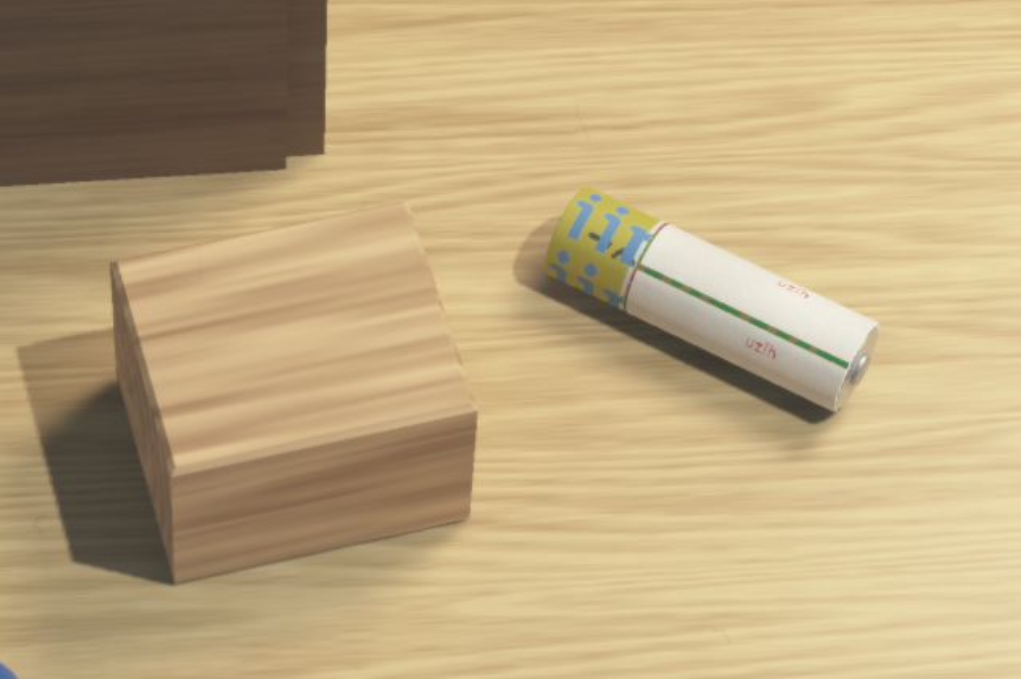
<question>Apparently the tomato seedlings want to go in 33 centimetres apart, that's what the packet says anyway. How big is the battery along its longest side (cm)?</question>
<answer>About 7.2 centimetres, I think.</answer>
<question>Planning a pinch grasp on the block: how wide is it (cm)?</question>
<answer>Somewhere near 7.2 centimetres.</answer>
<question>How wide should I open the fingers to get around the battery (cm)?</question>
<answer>2 centimetres</answer>
